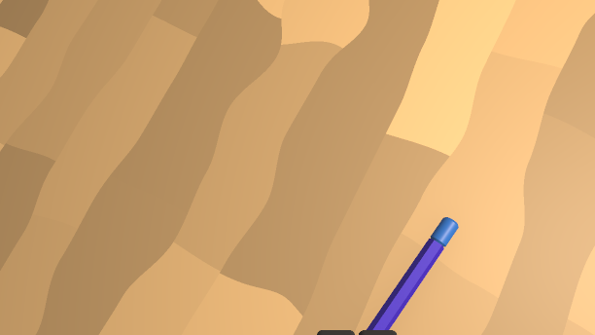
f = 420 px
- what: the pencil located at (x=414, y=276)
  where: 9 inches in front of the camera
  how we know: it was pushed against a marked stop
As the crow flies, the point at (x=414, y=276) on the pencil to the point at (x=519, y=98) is 5 inches.
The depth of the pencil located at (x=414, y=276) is 9 inches.
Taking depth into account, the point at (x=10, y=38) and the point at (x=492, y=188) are 14.1 inches apart.
